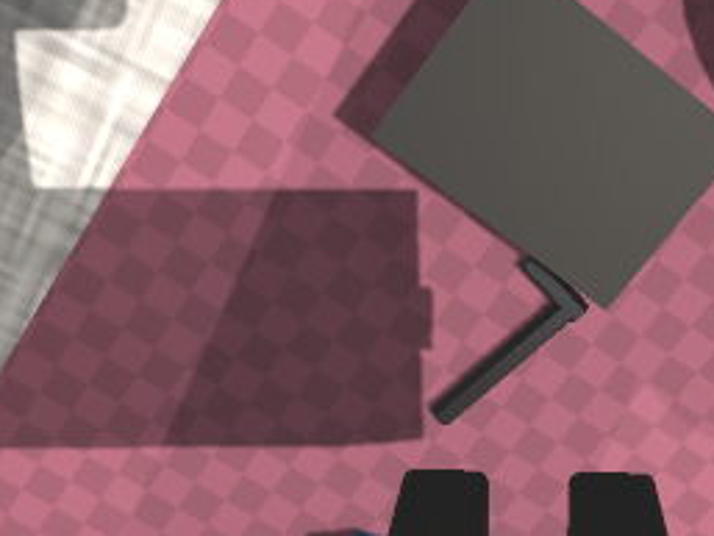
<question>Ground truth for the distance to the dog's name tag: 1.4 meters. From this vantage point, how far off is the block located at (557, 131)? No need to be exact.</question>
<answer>0.18 meters</answer>
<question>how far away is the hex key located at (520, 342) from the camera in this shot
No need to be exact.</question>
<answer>0.23 meters</answer>
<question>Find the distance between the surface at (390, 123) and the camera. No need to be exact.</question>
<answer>0.19 meters</answer>
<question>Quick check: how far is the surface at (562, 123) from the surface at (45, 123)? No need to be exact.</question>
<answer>0.12 meters</answer>
